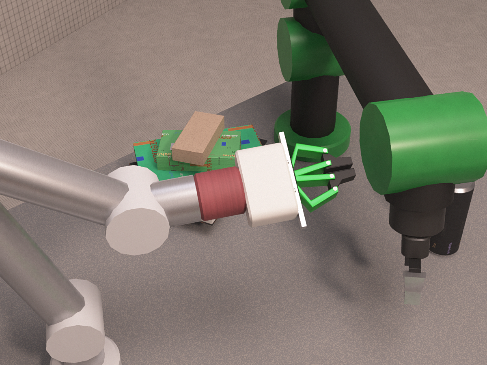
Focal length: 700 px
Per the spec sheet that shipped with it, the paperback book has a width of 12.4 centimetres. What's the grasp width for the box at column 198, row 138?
~5.7 centimetres
